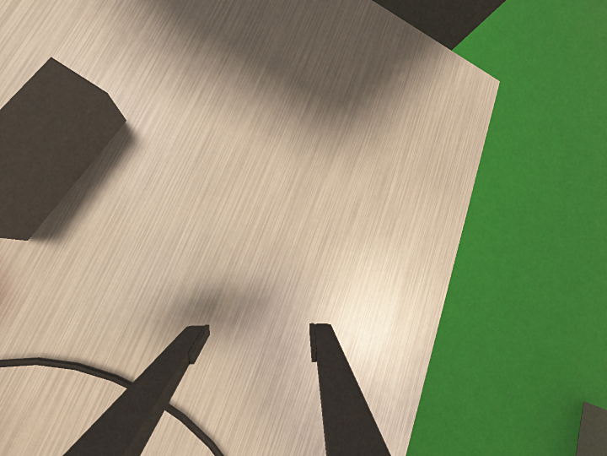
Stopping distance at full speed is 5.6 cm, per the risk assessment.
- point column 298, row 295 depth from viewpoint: 20.8 cm
